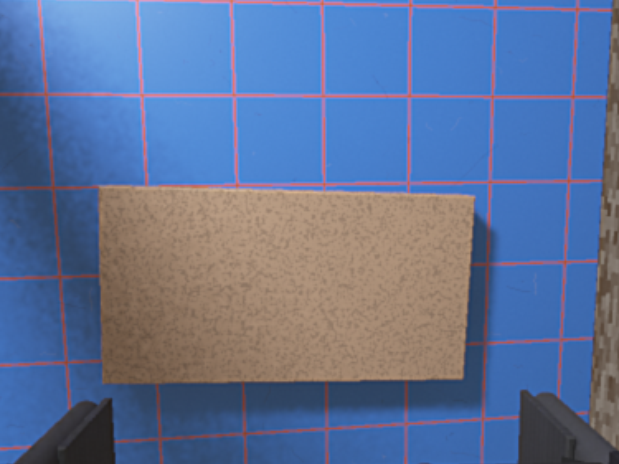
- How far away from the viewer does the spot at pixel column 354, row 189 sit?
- around 28.6 cm
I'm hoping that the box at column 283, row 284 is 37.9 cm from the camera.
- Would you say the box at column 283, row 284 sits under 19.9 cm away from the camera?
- no
